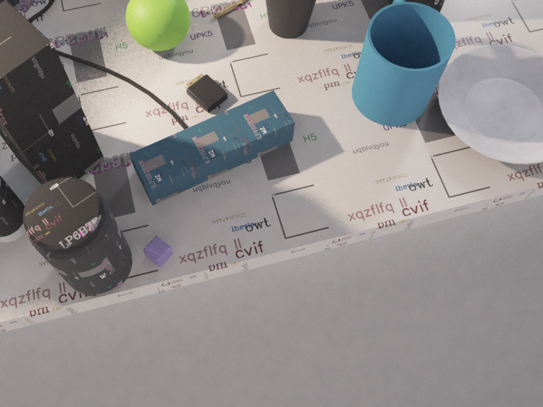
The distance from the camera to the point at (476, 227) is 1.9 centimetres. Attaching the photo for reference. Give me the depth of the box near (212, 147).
It's about 63.4 centimetres away.
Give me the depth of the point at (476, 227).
I think there's been a mix-up: it looks like 131.8 centimetres, not 1.9 centimetres.
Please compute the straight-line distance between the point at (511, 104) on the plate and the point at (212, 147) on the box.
Roughly 35.3 centimetres.
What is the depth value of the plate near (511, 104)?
I'd say 71.3 centimetres.
